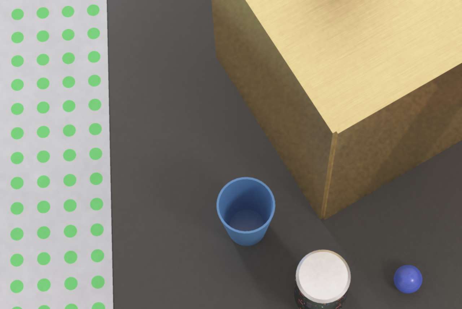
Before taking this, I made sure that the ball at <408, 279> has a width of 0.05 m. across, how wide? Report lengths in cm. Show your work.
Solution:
Actual size = 5.0 cm (your figure)
So the width is 5.0 cm.
